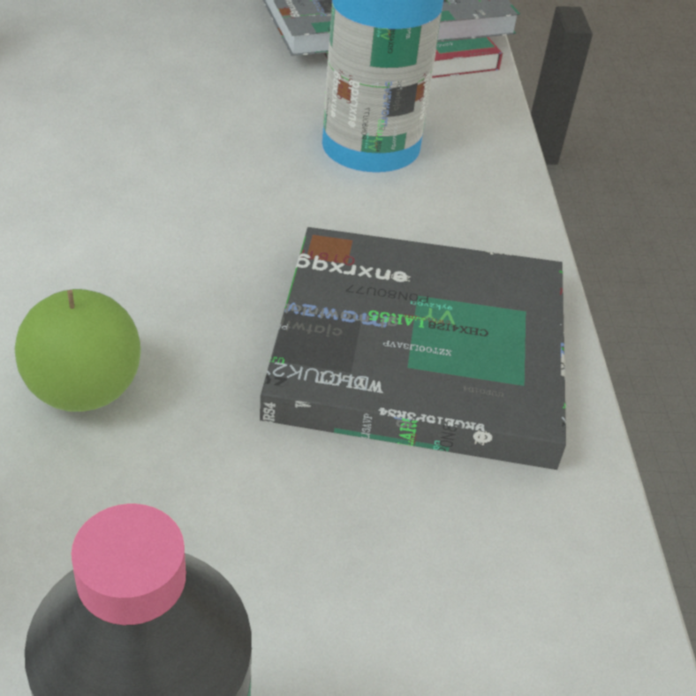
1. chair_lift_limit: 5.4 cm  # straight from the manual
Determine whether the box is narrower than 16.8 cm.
yes
